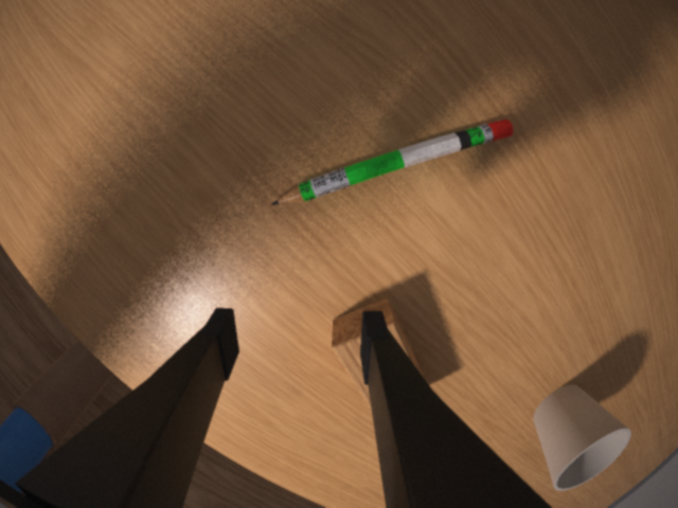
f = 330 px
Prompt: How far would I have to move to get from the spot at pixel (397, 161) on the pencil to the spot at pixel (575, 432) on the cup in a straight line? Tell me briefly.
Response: That's roughly 24.9cm.

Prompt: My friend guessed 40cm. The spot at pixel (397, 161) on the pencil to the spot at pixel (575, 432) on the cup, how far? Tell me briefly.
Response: Estimated: 24.9cm.

